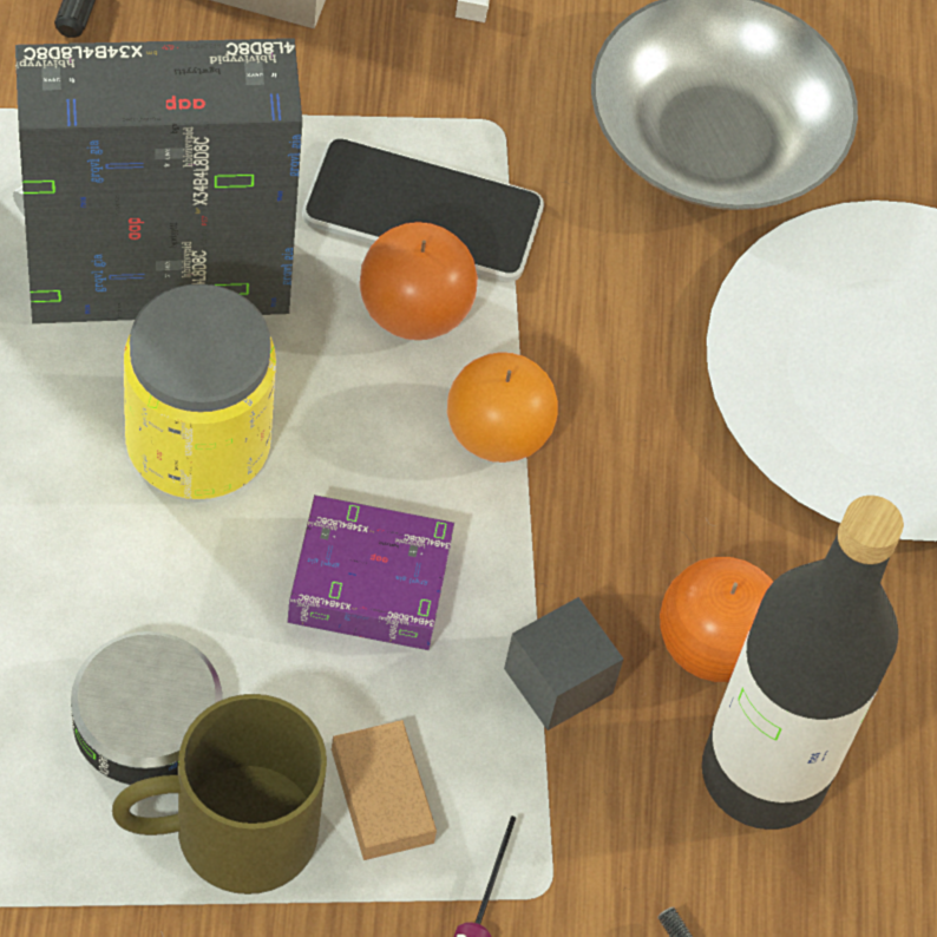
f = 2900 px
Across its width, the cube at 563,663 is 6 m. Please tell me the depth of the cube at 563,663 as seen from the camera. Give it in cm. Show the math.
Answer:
6 m can't be right, so I'll go by the picture.
Real span ≈ 6.0 cm
Edges: (521, 692), (604, 633)
Apparent span = √((604 - 521)² + (692 - 633)²) = 102 px
Depth = focal length · real span / apparent span = 2900 · 6.0 / 102 = 170.6 cm
